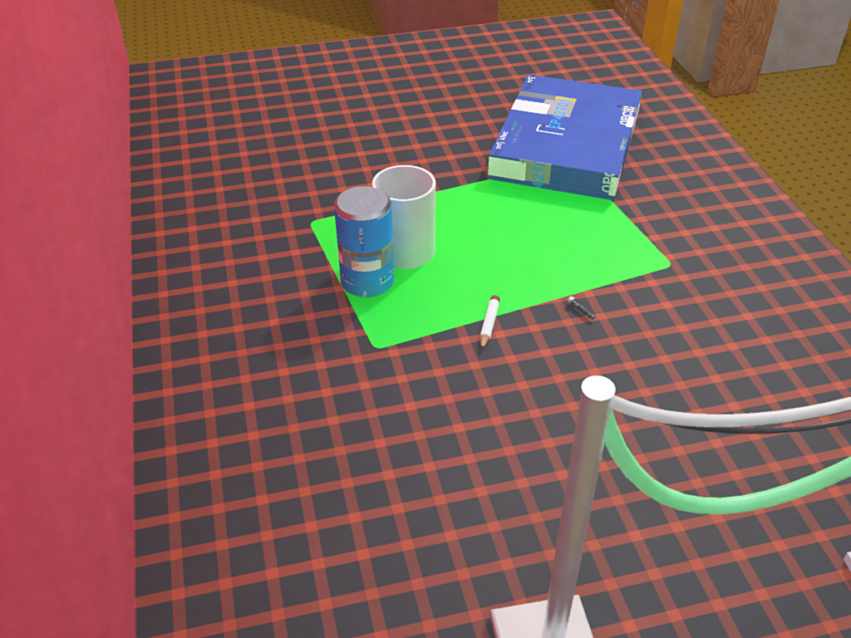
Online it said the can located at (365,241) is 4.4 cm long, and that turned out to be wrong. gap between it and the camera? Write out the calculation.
Physical size ~ 13.2 cm
Edge pixels: (361, 186), (368, 296)
Apparent size = sqrt((368 - 361)**2 + (296 - 186)**2) = 110 px
Focal length ~ 910 px
Depth = focal length * physical size / apparent size = 910 * 13.2 / 110 = 109.2 cm
